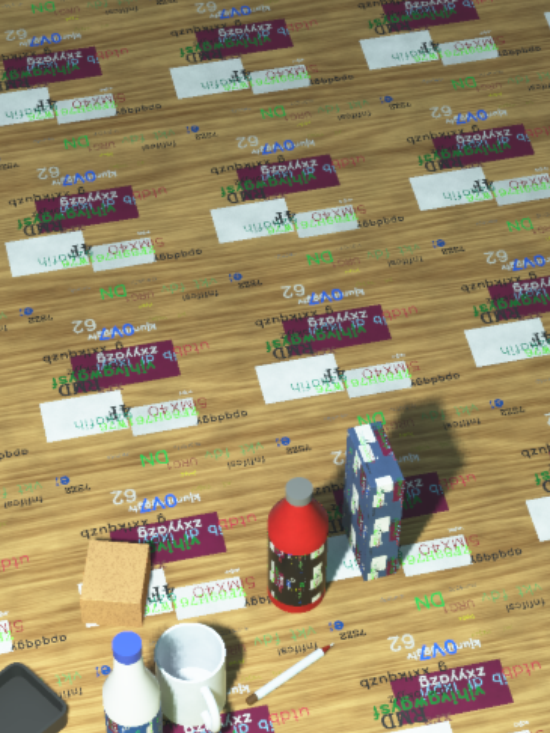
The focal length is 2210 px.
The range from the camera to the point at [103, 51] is 3.09 m.
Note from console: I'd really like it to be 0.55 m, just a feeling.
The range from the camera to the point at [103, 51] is 3.09 m.
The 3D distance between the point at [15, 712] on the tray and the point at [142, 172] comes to 0.83 m.
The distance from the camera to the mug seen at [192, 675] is 2.46 m.
